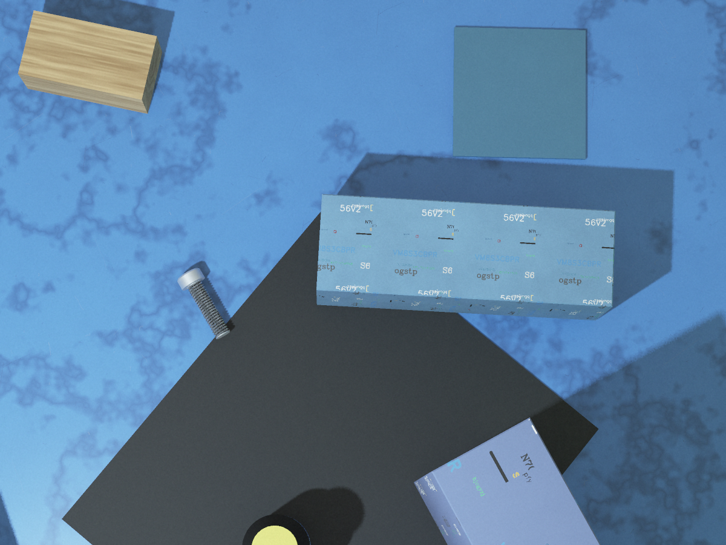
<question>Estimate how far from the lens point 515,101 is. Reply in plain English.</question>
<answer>The camera depth at point 515,101 is 124.7 cm.</answer>
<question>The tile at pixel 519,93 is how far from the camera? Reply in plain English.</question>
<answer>Along the camera's viewing axis, the tile at pixel 519,93 is 124.8 cm out.</answer>
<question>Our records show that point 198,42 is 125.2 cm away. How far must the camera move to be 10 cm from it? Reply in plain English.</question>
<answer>It works out to 115.2 cm.</answer>
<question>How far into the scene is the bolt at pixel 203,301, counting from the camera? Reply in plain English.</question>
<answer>The distance from the camera to the bolt at pixel 203,301 is 120.6 cm.</answer>
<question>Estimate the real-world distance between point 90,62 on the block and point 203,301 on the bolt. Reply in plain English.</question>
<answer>In the real scene, point 90,62 on the block and point 203,301 on the bolt are separated by 19 cm, point to point.</answer>
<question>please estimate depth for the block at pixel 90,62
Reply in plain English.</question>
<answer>The camera is separated from the block at pixel 90,62 by 120.6 cm.</answer>
